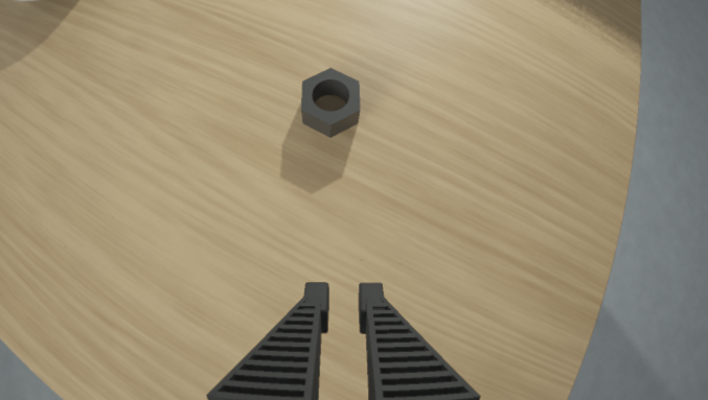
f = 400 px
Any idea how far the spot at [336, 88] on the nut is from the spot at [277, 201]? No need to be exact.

About 0.09 meters

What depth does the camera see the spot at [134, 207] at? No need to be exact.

About 0.25 meters

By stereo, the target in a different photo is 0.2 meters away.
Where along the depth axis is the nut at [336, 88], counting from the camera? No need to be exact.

About 0.27 meters

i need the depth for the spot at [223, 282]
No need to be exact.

About 0.24 meters

